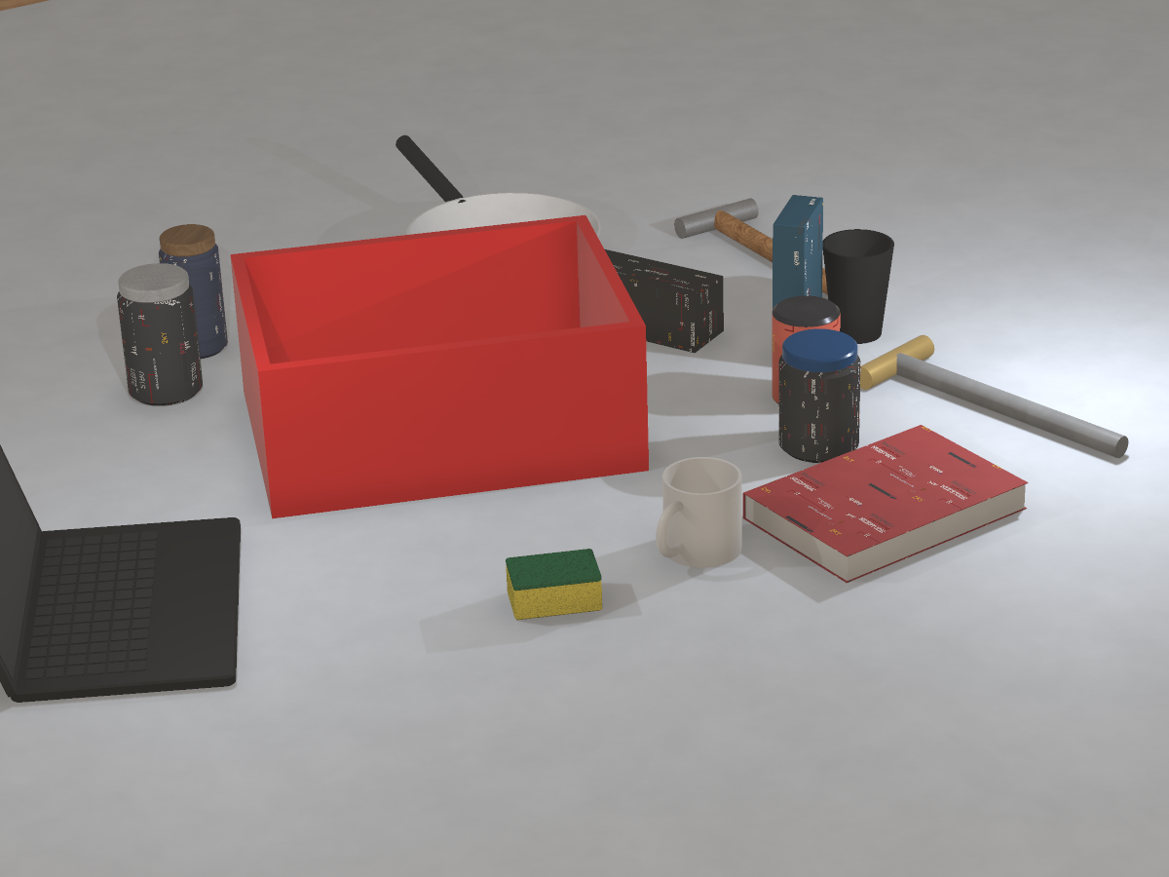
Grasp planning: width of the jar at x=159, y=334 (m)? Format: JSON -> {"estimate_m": 0.08}
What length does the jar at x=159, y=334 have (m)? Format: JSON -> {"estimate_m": 0.16}
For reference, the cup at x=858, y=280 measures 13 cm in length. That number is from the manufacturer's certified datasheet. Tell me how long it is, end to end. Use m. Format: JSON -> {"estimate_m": 0.13}
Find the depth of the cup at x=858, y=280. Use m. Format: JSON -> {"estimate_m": 3.05}
